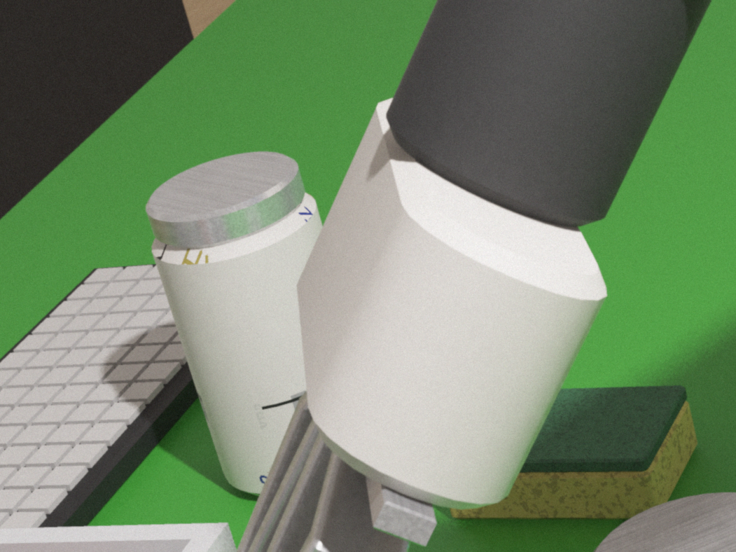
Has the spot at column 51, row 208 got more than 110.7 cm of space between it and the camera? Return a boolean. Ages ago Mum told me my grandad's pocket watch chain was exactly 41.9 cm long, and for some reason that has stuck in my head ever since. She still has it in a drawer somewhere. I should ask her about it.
true
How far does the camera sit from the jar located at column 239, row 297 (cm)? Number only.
89.3
